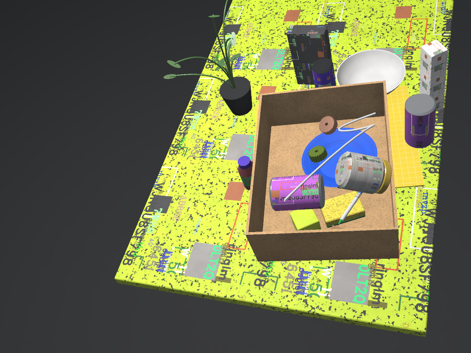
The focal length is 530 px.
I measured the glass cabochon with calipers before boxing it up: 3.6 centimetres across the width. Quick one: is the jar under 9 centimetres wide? Yes.
